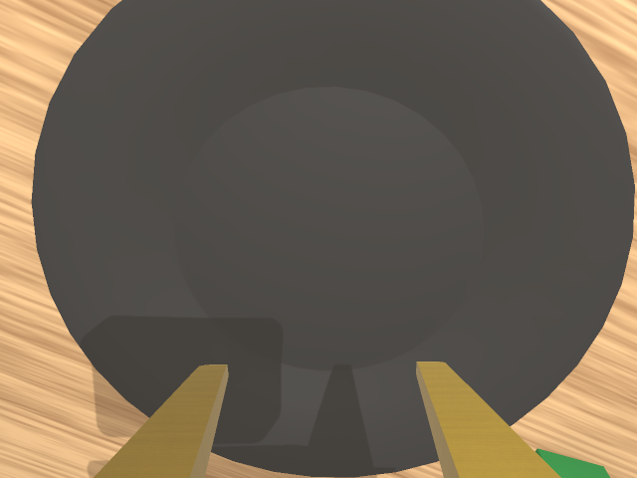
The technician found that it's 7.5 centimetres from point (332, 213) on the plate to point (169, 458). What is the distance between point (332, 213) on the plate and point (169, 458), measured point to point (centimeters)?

7.5 centimetres

